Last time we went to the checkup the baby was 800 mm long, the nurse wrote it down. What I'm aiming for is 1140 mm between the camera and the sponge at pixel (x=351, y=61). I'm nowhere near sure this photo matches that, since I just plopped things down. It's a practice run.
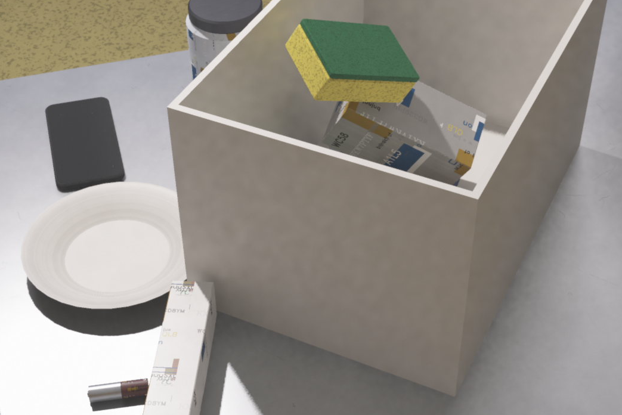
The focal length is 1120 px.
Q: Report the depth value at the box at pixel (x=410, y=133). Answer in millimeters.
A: 1013
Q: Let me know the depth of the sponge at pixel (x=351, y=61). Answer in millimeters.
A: 947
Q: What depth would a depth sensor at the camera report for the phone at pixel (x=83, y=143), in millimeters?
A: 1193
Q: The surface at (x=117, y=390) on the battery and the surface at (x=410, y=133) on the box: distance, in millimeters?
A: 343
